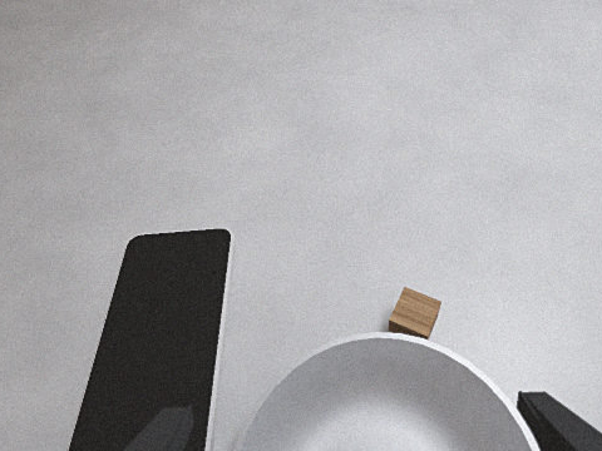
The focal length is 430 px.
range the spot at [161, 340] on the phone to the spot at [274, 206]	12 cm.
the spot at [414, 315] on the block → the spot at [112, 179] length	26 cm.
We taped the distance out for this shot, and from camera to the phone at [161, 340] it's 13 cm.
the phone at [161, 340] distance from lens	13 cm.
